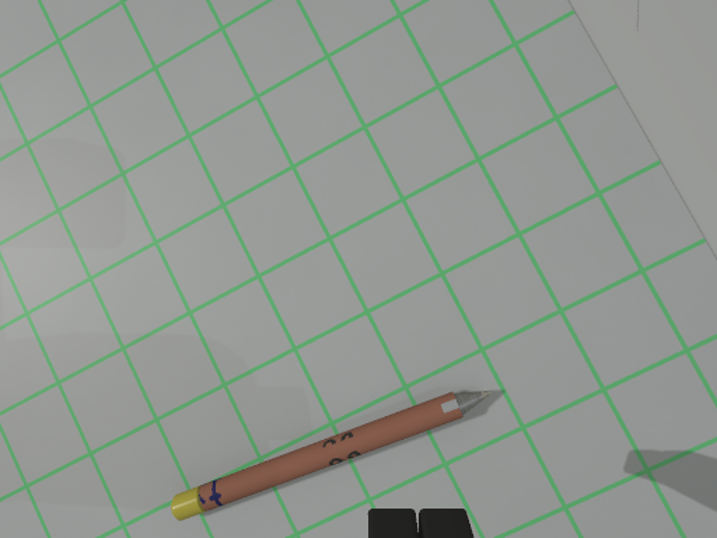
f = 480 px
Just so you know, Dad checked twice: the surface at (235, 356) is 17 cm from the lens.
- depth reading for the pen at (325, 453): 16 cm
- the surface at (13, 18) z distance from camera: 18 cm
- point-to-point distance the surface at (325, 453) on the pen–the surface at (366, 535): 3 cm
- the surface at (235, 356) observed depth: 17 cm
